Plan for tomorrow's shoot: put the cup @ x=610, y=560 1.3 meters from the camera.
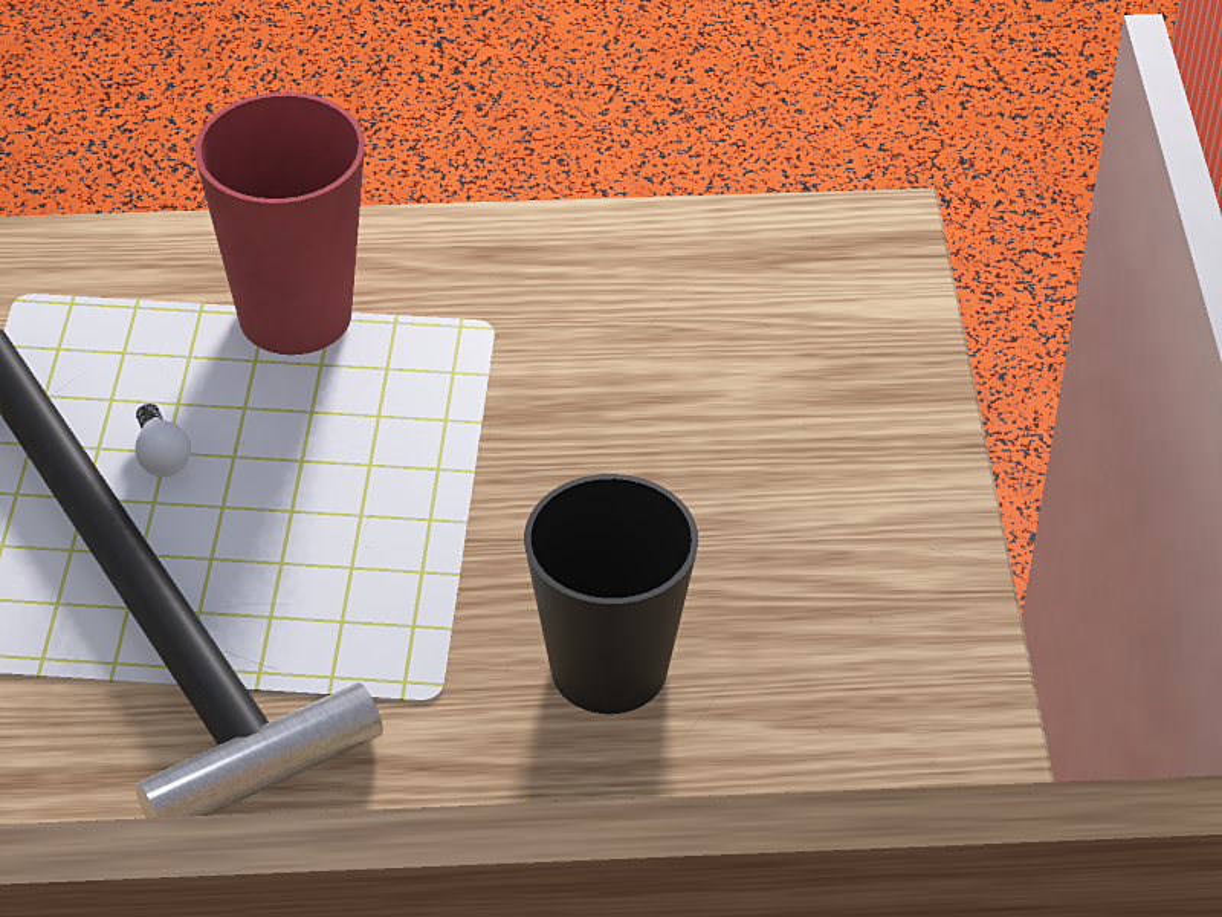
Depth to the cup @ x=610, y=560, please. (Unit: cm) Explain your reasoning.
Physical size ~ 7.0 cm
Edges: (531, 574), (681, 610)
Apparent size = sqrt((681 - 531)**2 + (610 - 574)**2) = 154 px
Focal length ~ 2980 px
Distance from the camera = focal length * physical size / apparent size = 2980 * 7.0 / 154 = 135.5 cm
